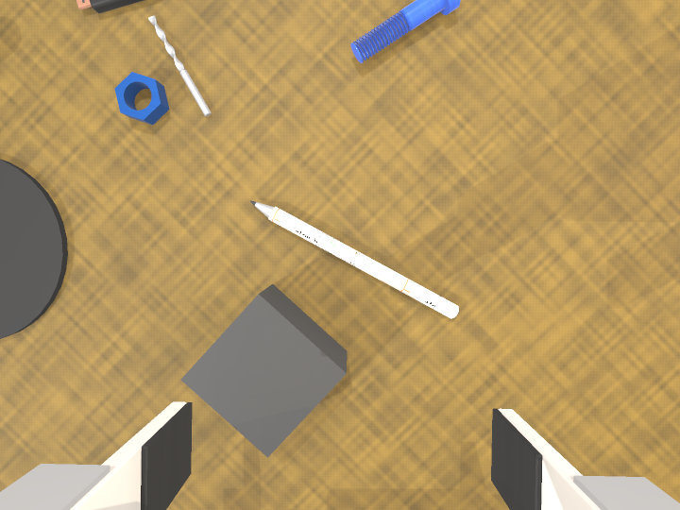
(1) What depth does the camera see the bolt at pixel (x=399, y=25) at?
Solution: about 19.8 centimetres
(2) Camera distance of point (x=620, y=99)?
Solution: about 20.8 centimetres
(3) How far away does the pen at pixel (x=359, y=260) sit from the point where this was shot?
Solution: about 20.8 centimetres
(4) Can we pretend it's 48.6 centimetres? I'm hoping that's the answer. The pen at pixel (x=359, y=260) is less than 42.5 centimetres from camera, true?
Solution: yes
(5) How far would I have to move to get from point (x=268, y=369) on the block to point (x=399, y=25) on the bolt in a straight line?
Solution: about 16.1 centimetres
